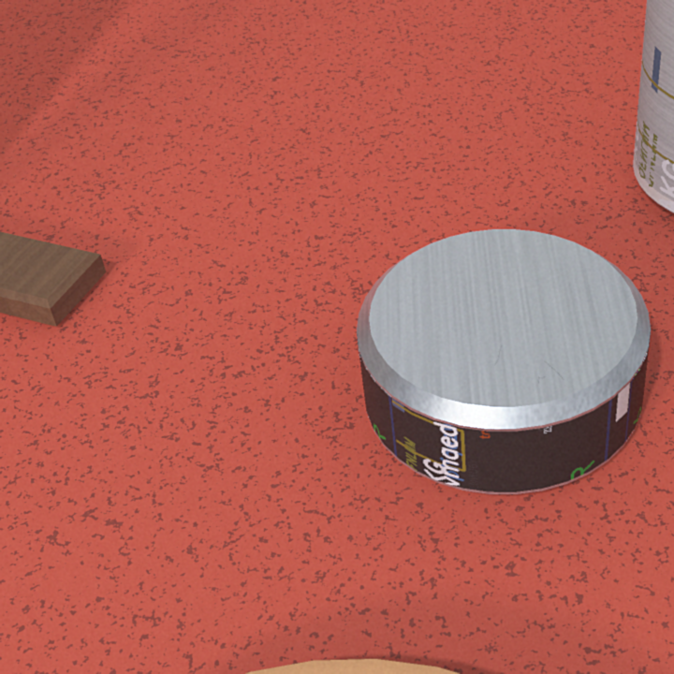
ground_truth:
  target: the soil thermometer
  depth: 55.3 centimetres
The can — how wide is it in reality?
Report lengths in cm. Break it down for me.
Depth ≈ 32.2 cm
Opposite edges: (360, 361), (647, 361)
Apparent size = 647 - 360 = 287 px
Focal length ≈ 1150 px
True size = depth × apparent size / focal length = 32.2 × 287 / 1150 = 8.0 cm
